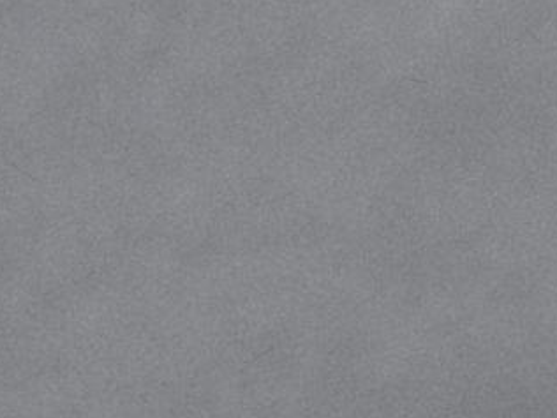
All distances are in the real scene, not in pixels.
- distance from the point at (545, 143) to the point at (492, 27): 0.033 m
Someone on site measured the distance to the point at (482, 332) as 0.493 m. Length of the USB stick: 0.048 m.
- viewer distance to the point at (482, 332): 0.493 m
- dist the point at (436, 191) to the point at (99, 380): 0.067 m
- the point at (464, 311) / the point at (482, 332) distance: 0.008 m
